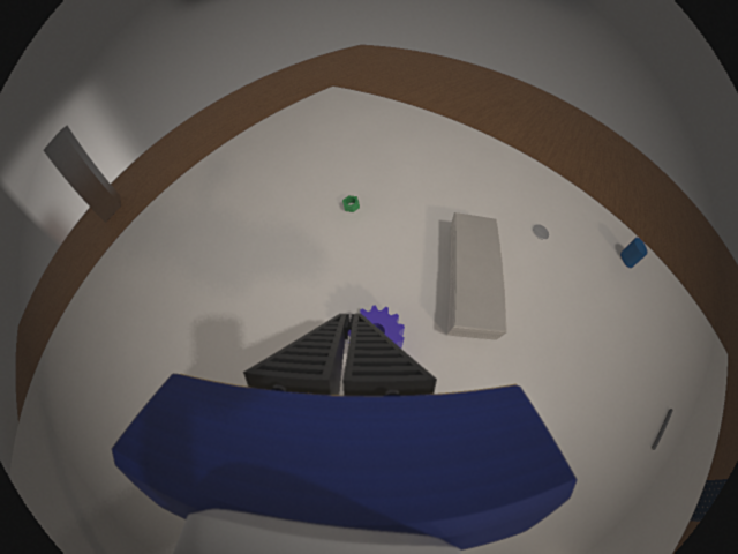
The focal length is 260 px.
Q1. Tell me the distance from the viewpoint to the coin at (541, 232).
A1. 22.8cm.

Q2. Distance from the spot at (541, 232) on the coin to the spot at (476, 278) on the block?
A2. 11.9cm.

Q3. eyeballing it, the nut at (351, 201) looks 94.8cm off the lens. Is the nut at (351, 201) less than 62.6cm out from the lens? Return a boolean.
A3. True

